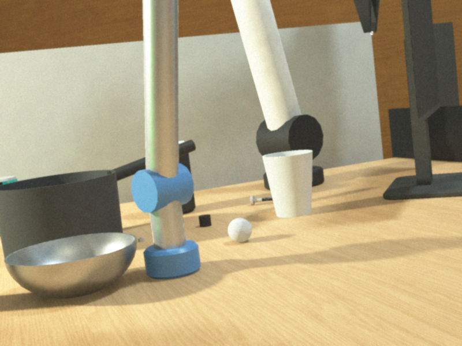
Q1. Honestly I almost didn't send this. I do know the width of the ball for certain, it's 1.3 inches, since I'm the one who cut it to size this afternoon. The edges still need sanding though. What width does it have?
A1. 1.3 inches

